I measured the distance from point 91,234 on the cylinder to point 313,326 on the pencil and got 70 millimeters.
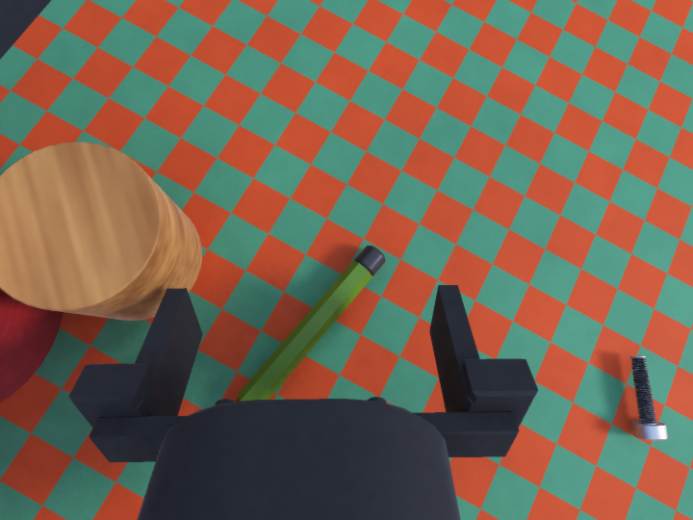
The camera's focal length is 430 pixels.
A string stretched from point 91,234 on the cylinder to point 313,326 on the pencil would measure 70 millimeters.
